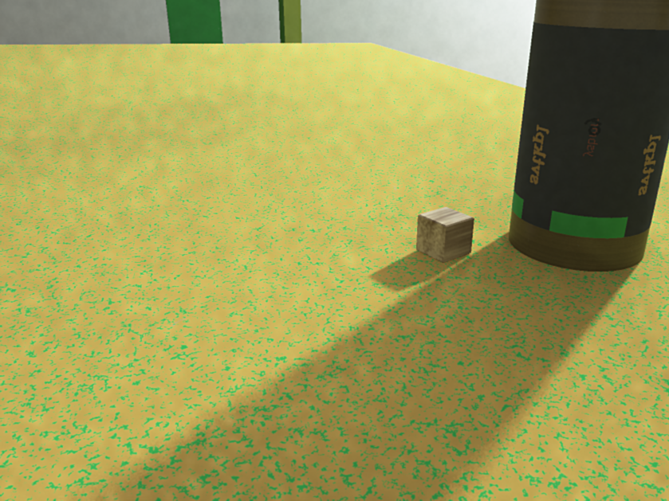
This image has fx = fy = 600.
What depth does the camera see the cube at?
24.5 cm
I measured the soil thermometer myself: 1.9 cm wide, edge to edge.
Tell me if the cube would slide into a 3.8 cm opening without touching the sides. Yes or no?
Yes
